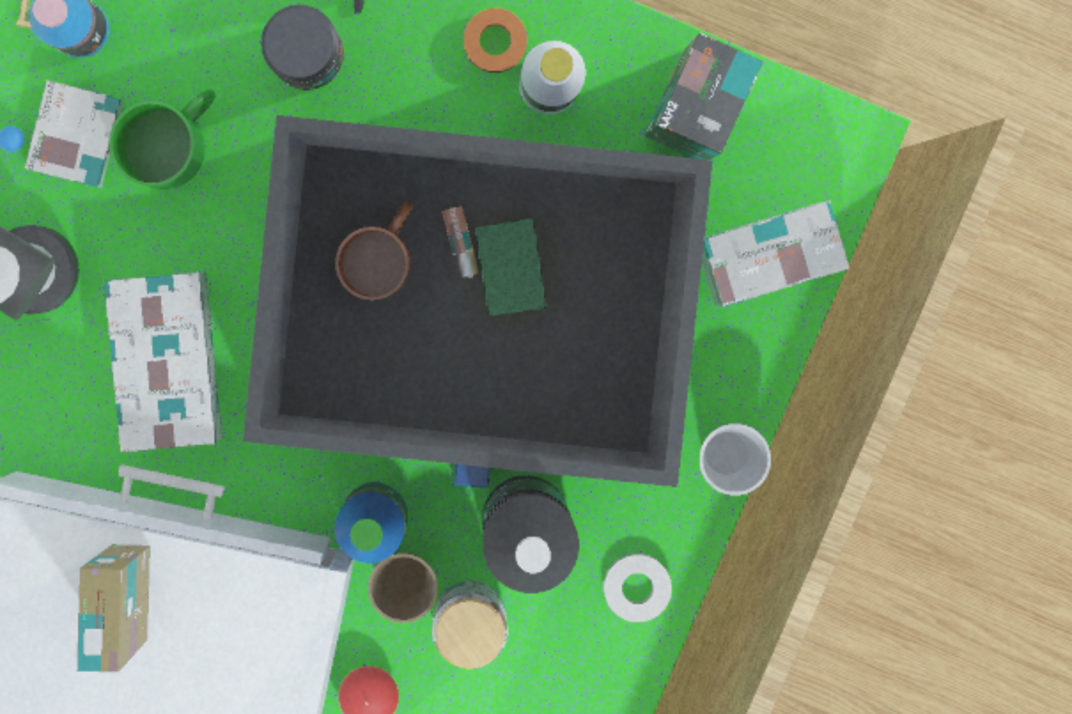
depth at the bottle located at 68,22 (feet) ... 7.2
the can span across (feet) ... 0.3
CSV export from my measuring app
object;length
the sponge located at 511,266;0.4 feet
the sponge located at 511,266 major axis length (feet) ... 0.4
